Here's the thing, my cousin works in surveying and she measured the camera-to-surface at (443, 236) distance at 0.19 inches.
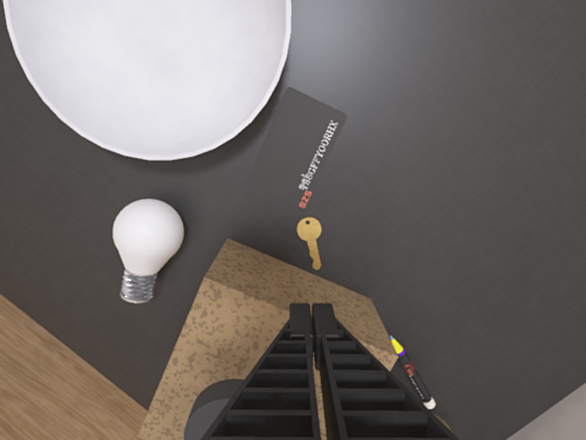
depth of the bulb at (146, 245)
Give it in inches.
about 10.4 inches

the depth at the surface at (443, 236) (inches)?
About 12.5 inches, going by the photo. Is 0.19 inches a typo?

